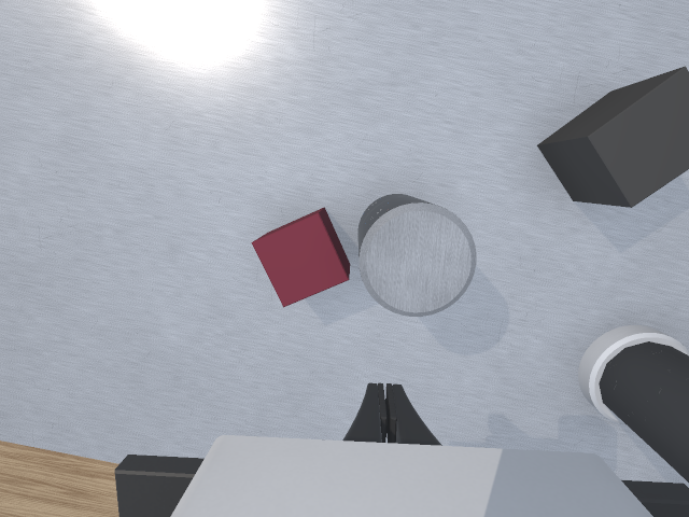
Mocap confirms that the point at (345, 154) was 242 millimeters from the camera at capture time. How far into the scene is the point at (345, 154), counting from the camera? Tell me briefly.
242 millimeters from the camera.
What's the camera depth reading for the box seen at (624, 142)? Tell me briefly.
184 millimeters.
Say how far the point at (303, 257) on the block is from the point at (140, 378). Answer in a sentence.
It comes to 169 millimeters.
